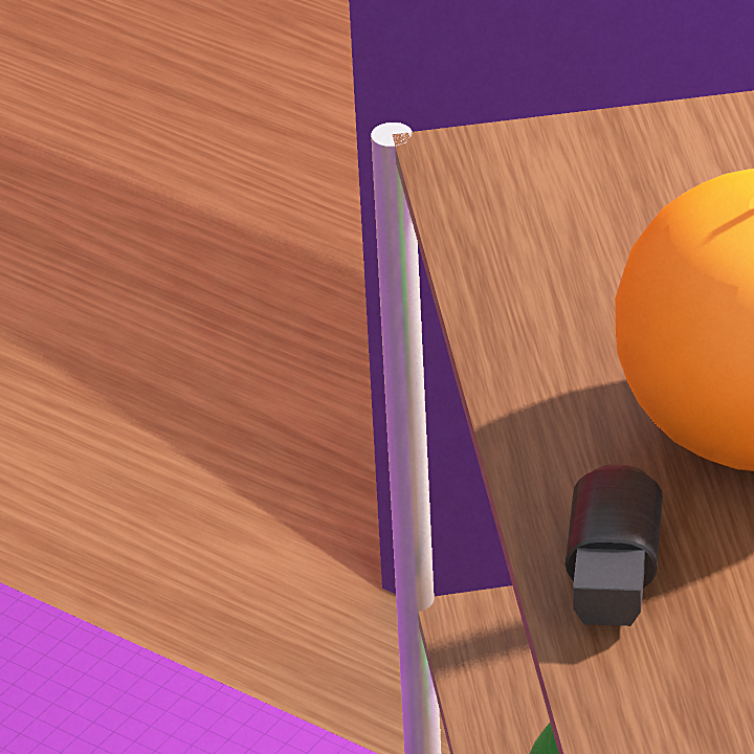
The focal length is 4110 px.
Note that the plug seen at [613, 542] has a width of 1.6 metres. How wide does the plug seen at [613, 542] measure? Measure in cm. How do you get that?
1.6 metres can't be right, so I'll go by the picture.
Distance ≈ 104.8 cm
Opposite edges: (568, 541), (657, 548)
Size in the image = √((657 - 568)² + (548 - 541)²) = 89 px
Actual size = distance · size in the image / focal length = 104.8 · 89 / 4110 = 2.3 cm
